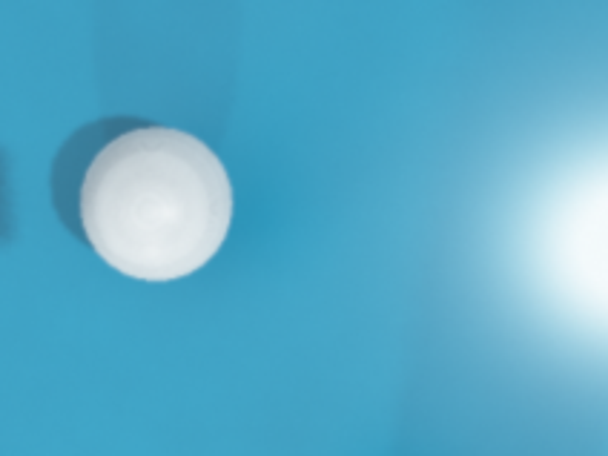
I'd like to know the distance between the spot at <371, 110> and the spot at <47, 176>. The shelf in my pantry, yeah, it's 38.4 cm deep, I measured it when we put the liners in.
The distance is about 9.9 cm.

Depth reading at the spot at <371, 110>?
About 28.2 cm from the camera.

